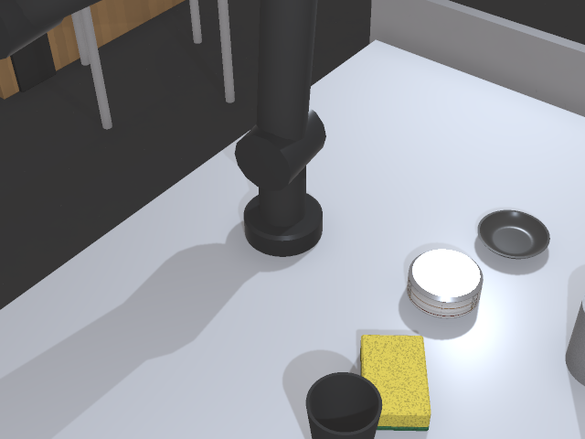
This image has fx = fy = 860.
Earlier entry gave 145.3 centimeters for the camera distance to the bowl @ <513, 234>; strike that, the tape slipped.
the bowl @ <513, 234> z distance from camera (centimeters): 107
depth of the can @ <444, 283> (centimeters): 96.6
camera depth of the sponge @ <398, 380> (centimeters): 87.4
